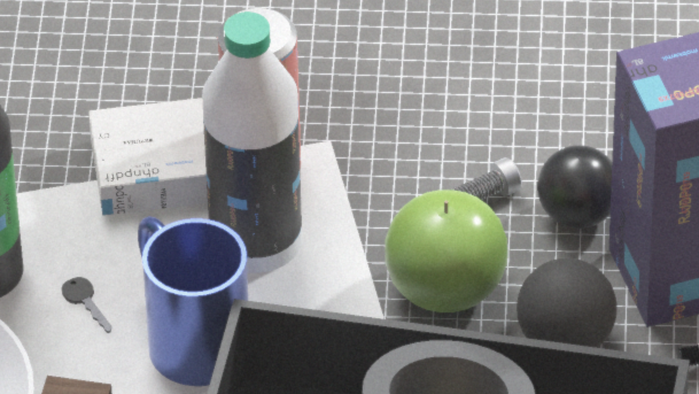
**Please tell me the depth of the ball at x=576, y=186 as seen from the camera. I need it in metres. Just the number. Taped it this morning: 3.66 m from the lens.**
3.66

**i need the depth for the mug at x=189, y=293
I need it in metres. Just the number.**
3.53

